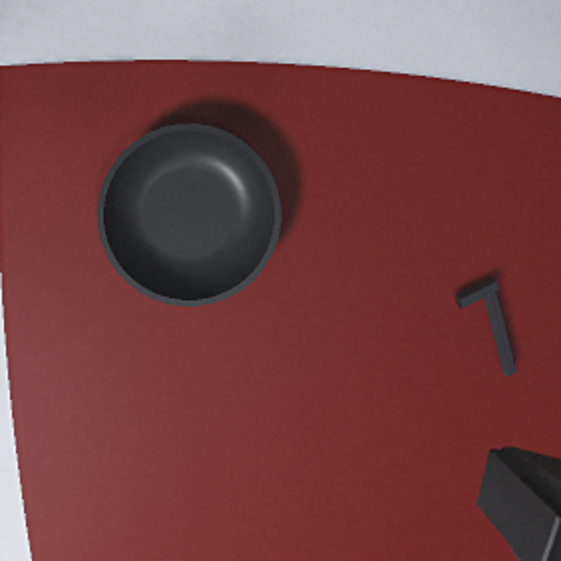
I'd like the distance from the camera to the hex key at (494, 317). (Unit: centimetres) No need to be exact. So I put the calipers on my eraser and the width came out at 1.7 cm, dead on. Roughly 30 cm.
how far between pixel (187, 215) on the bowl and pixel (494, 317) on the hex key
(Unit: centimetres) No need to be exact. Roughly 17 cm.
